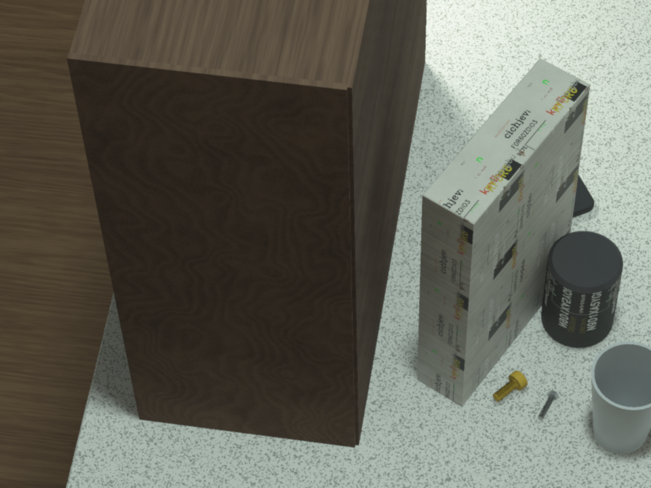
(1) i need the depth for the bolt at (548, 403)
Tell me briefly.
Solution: 2 metres from the camera.
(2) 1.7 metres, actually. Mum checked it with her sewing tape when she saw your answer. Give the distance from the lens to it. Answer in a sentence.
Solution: The camera is 1.7 metres from the bolt at (548, 403).
